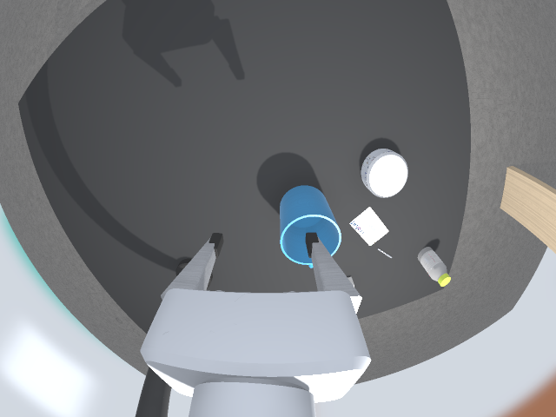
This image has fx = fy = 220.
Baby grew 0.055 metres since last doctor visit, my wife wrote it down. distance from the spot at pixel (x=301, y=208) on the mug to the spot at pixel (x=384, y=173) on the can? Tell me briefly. The distance is about 0.161 metres.
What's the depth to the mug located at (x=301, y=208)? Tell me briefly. Somewhere near 0.308 metres.
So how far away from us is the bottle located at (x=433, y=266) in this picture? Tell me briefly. 0.399 metres from the camera.
